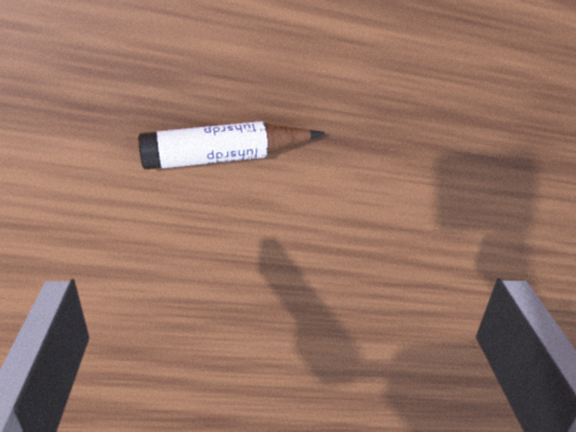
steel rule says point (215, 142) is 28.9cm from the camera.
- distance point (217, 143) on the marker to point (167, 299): 12.6cm
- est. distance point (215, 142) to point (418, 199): 15.8cm
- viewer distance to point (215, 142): 28.9cm
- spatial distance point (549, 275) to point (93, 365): 36.6cm
